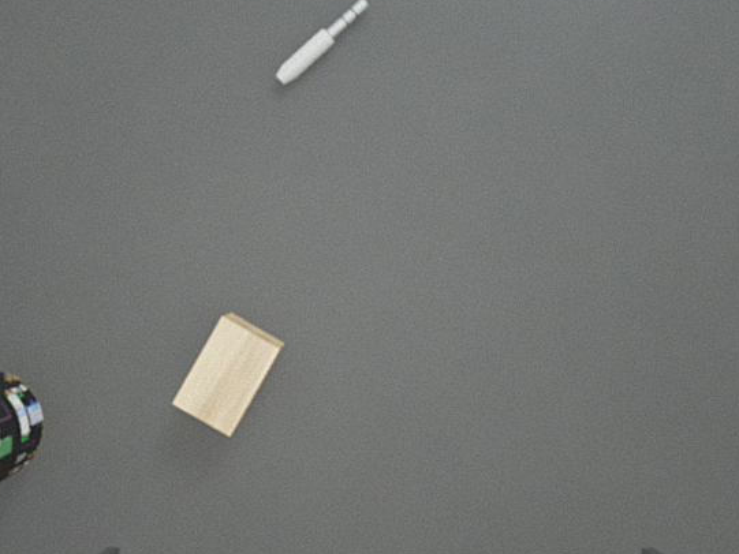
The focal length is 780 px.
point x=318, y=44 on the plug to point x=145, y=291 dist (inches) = 7.1
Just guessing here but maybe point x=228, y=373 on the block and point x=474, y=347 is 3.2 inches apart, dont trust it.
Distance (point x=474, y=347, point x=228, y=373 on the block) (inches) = 5.8
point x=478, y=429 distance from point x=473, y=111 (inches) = 7.5
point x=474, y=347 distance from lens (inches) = 18.6
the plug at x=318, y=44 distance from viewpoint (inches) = 18
